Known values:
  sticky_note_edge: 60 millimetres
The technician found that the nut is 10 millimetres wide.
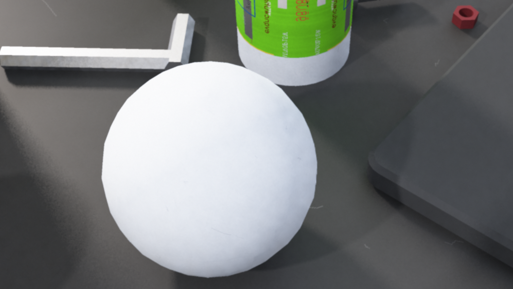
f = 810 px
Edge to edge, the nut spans 10 millimetres.
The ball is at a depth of 216 millimetres.
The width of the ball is 62 millimetres.
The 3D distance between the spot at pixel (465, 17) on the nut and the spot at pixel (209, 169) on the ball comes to 167 millimetres.
